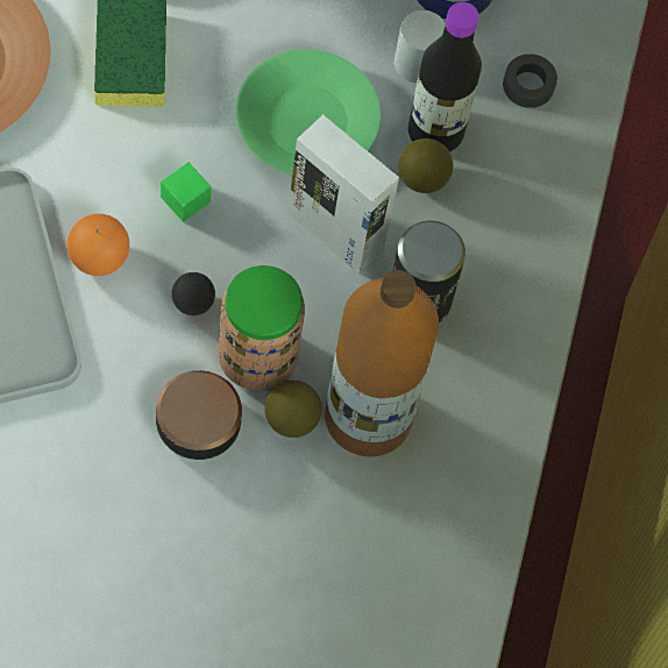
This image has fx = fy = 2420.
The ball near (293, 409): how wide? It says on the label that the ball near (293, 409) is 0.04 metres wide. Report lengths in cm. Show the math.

Actual size ≈ 4.0 cm (your figure)
Answer: 4.0 cm
